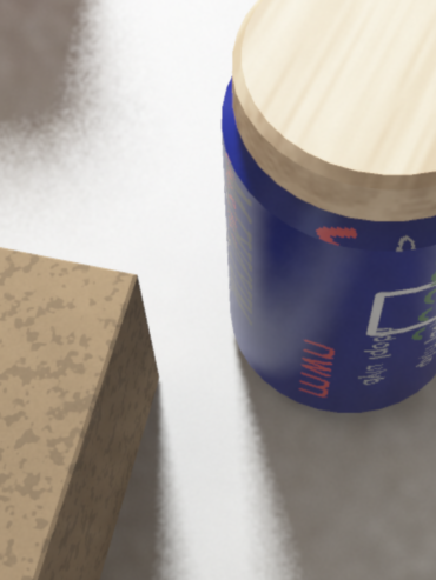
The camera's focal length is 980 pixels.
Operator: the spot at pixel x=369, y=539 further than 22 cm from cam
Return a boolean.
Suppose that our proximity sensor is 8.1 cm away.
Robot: True
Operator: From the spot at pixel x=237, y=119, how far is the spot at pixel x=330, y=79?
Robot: 2.1 cm.
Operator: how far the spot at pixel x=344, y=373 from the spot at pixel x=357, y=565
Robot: 5.2 cm.
